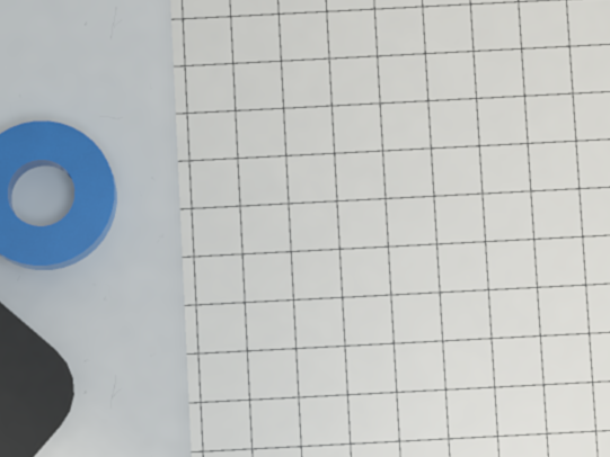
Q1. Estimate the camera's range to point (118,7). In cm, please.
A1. 134 centimeters.

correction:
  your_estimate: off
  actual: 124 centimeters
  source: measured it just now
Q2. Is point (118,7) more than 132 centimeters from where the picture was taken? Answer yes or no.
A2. No.

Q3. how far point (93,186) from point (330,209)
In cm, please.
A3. 11 centimeters.

